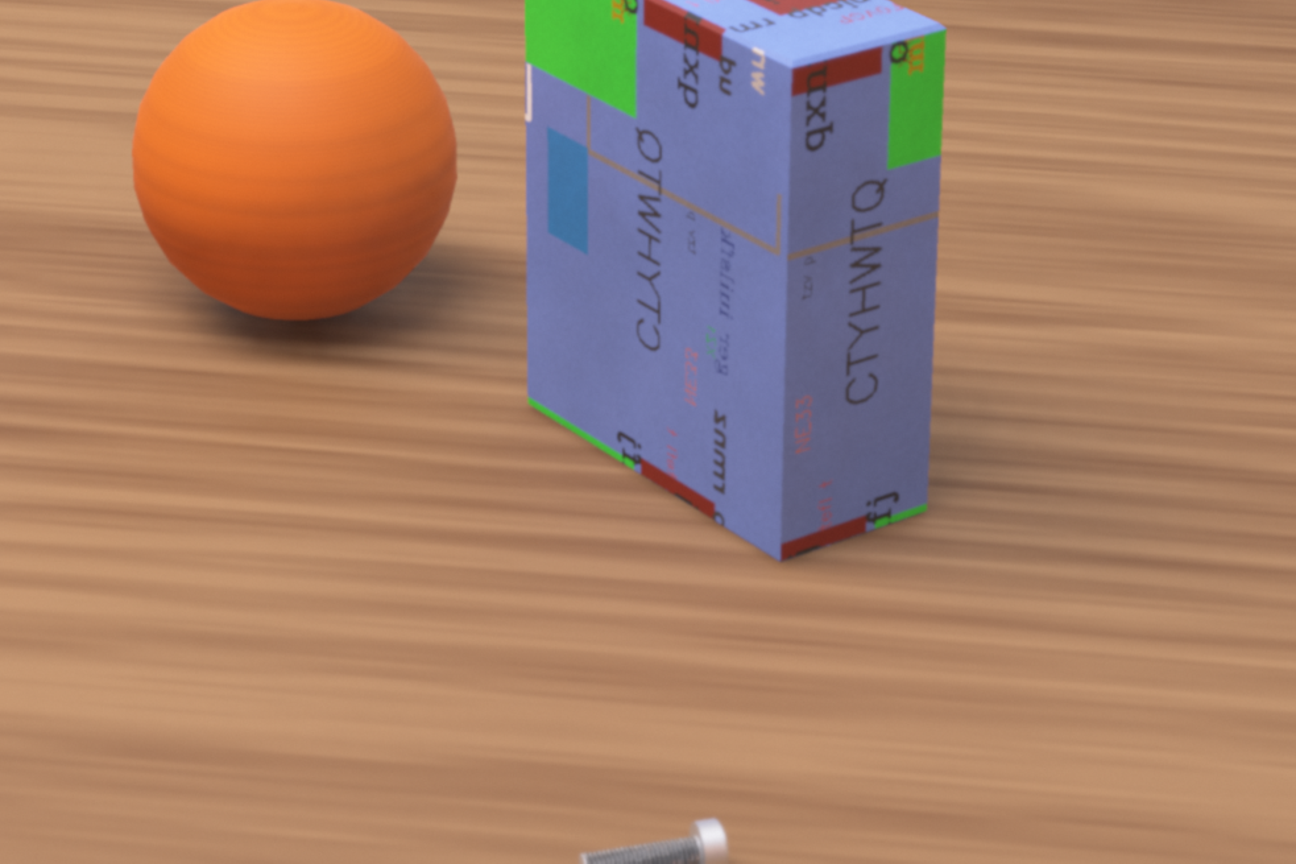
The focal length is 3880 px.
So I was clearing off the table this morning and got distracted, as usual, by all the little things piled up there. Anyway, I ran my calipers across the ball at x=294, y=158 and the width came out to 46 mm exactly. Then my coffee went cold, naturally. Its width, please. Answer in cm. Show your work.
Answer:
True span ≈ 4.6 cm (your figure)
No estimate is needed, so the answer is 4.6 cm.
